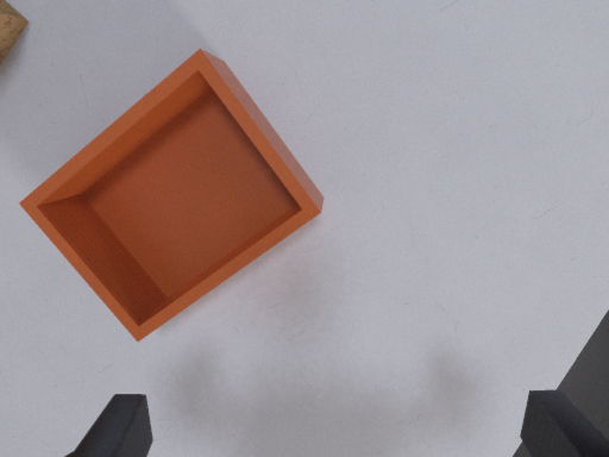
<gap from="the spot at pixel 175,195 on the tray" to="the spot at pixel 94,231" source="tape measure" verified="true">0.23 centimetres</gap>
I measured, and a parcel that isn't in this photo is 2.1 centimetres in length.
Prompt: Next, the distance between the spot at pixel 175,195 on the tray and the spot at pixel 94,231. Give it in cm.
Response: That 0.23 centimetres doesn't fit this picture. I'd estimate 4.1 centimetres.

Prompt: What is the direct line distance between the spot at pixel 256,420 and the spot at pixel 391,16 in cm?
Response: ~21.5 centimetres

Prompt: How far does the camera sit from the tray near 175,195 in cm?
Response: ~21.6 centimetres

